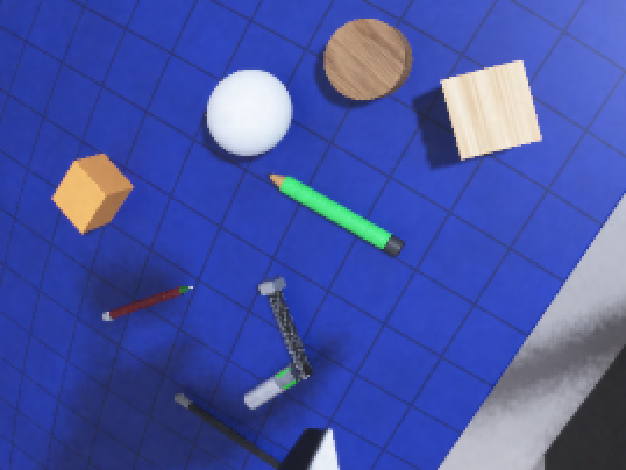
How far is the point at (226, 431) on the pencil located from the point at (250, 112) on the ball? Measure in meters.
I get 0.263 m.
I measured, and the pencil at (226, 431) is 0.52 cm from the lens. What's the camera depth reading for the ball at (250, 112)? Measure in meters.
The ball at (250, 112) sits about 0.406 m away.
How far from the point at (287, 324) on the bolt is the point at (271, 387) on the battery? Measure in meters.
About 0.054 m apart.
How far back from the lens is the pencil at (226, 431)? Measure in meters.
That 0.52 cm doesn't fit this picture. I'd estimate 0.524 m.
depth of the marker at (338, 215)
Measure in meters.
0.446 m or so.
